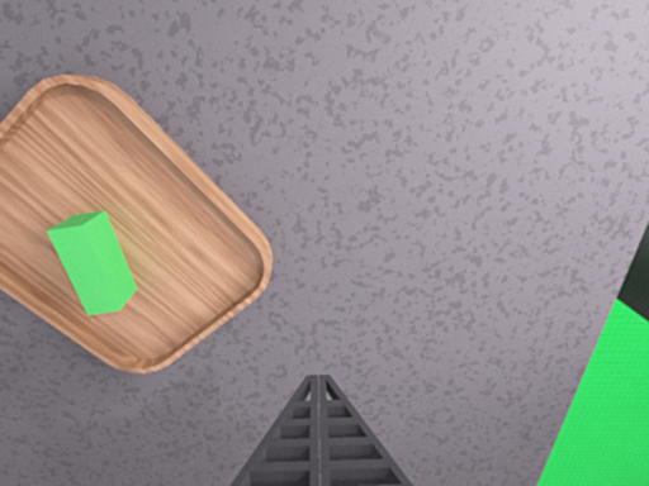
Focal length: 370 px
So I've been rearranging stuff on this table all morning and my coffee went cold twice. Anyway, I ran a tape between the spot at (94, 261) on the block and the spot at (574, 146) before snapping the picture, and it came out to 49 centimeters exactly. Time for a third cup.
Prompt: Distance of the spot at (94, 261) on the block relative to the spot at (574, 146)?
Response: From what you told me, 49 centimeters.

